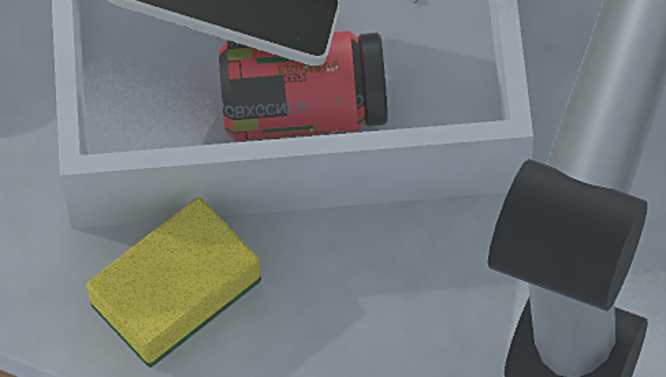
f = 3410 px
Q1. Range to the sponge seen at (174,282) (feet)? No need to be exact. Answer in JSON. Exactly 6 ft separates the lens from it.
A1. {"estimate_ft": 6}

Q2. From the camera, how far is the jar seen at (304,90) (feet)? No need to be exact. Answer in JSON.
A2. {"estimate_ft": 6}

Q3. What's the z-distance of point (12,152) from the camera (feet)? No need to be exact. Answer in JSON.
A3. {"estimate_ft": 6}

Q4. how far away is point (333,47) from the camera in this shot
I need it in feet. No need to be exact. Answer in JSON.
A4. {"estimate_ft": 6}

